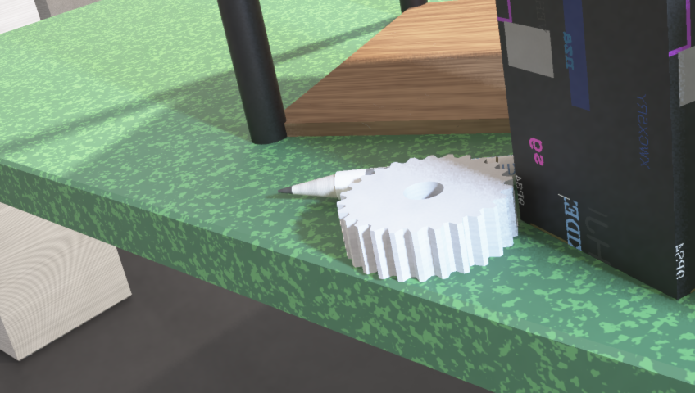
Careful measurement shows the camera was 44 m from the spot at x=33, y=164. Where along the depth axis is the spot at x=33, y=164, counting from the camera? I think there's been a mix-up: it looks like 43.8 cm, not 44 m.
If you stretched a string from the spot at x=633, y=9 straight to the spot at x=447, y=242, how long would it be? 8.9 cm
